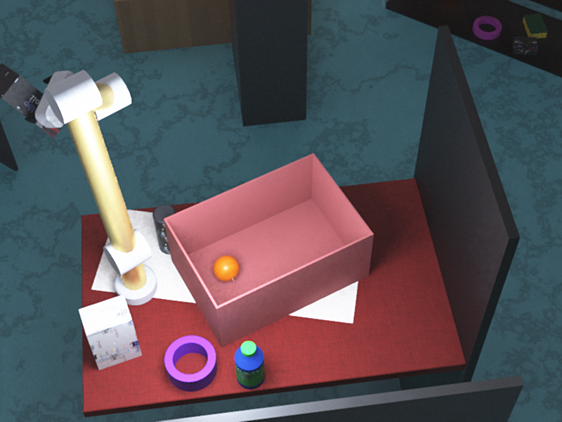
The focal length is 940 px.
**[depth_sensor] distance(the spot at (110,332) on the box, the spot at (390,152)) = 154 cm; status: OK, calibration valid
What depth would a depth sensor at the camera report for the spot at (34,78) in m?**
3.28

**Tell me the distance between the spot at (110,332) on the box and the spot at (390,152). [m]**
1.54

